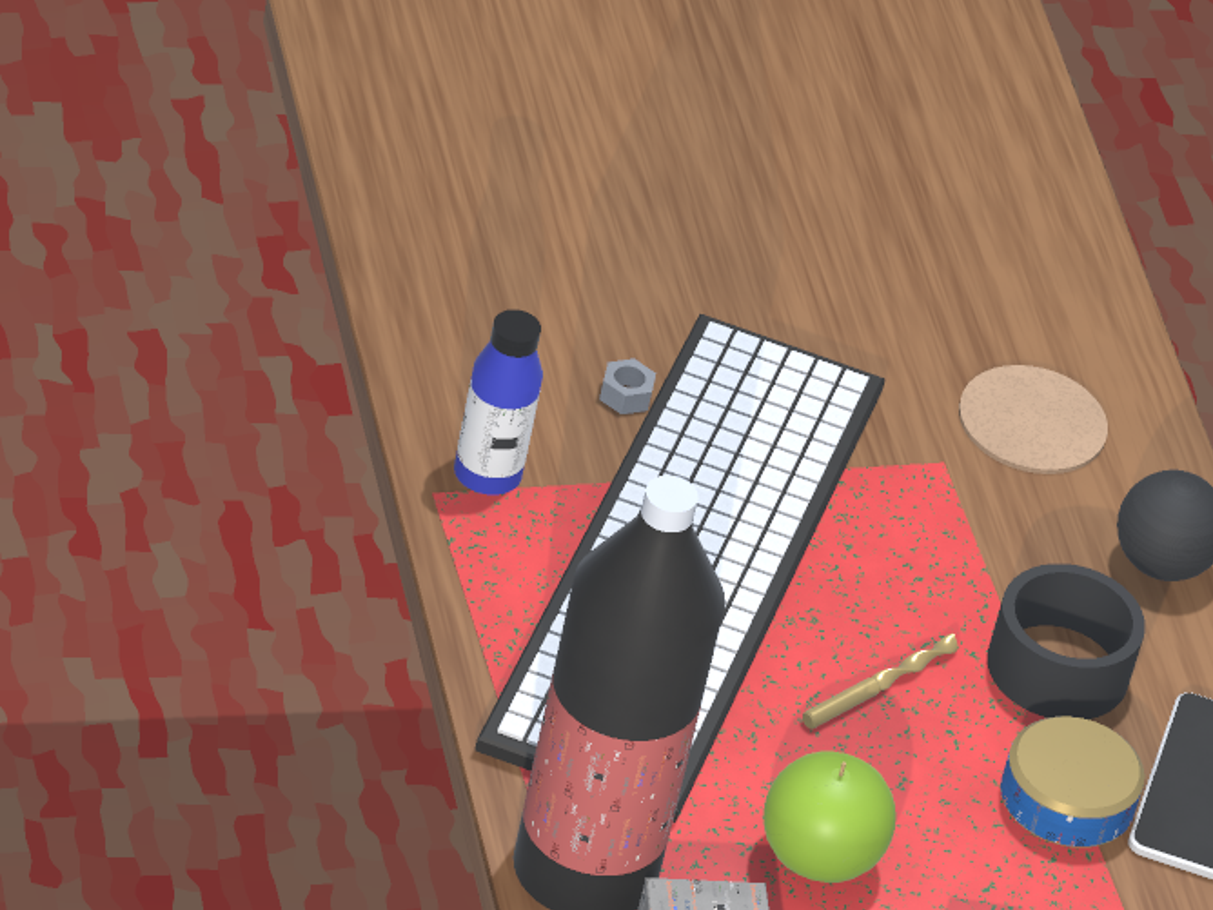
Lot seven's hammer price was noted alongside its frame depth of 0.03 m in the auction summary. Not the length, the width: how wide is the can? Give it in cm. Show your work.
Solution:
Distance ≈ 368.1 cm
Opposite edges: (1006, 760), (1137, 803)
Span in the image = sqrt((1137 - 1006)^2 + (803 - 760)^2) = 138 px
Focal length ≈ 6020 px
Physical span = distance * span in the image / focal length = 368.1 * 138 / 6020 = 8.4 cm
